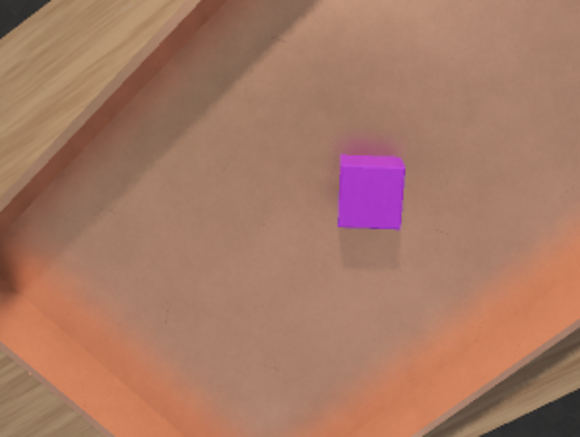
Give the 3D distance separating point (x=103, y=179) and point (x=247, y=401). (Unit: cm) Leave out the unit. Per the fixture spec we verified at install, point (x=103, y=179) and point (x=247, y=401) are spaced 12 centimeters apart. 12
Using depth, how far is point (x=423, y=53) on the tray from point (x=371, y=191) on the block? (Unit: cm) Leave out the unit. 5.8
